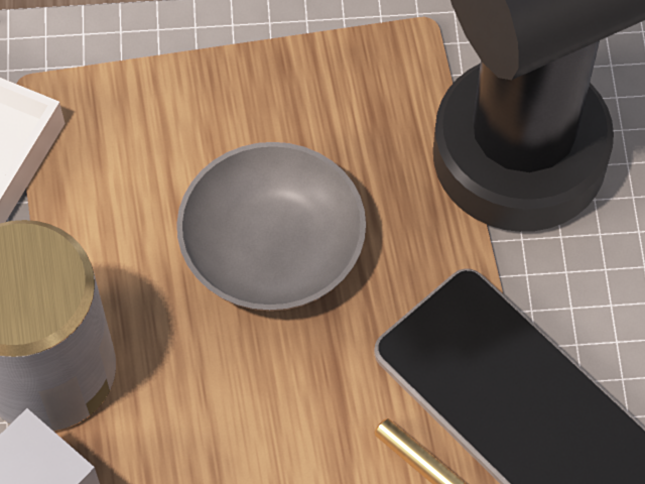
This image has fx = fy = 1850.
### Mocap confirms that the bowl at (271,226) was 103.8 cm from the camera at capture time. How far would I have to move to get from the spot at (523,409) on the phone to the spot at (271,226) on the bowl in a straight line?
17.7 cm

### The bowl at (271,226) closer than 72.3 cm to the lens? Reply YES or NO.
NO

